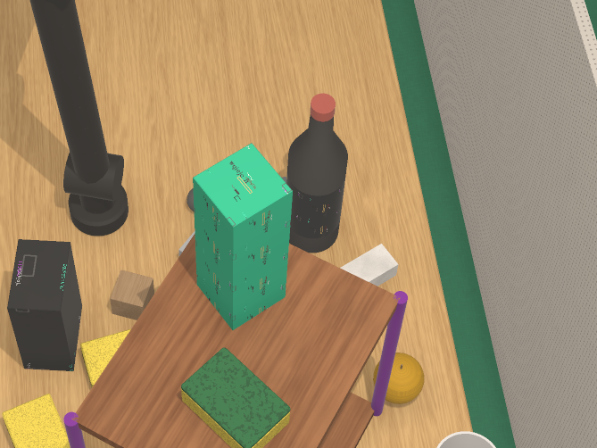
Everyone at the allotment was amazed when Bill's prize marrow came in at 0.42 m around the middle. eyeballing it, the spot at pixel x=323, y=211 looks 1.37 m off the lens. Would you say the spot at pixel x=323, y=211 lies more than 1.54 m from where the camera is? yes
